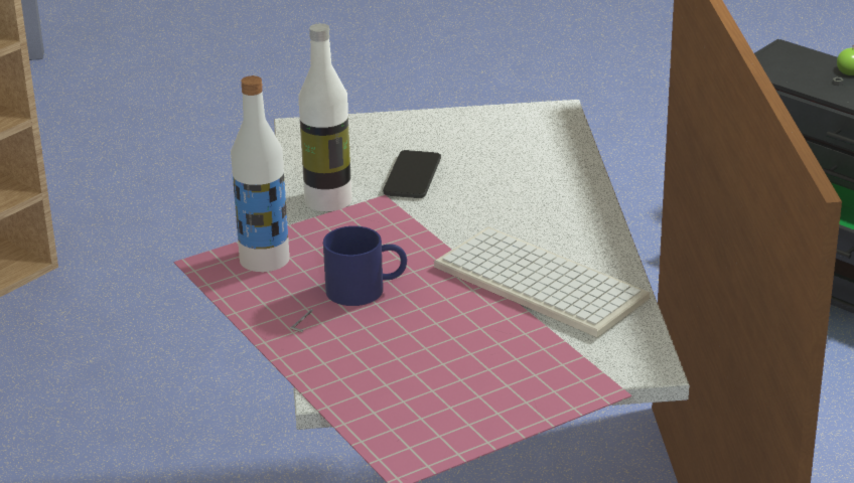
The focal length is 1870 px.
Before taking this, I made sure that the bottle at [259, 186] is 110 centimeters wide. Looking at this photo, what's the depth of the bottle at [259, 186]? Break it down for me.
110 centimeters can't be right, so I'll go by the picture.
Real size ≈ 7.3 cm
Opposite edges: (233, 175), (283, 171)
Size in pixels = sqrt((283 - 233)^2 + (175 - 171)^2) = 50 px
Depth = focal length * real size / size in pixels = 1870 * 7.3 / 50 = 273.0 cm
